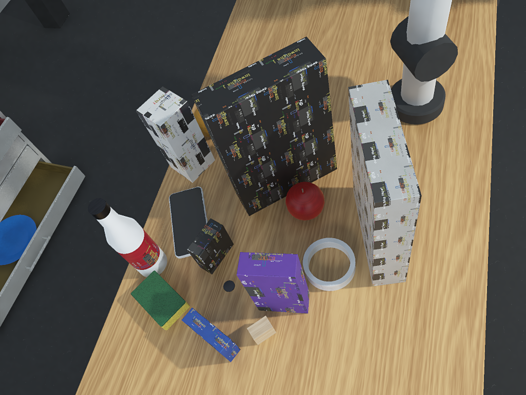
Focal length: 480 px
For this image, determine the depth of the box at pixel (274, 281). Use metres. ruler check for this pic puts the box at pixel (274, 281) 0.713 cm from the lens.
Roughly 0.713 m. The 0.713 cm figure must have the wrong number or unit.
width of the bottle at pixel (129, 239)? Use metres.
About 0.058 m.
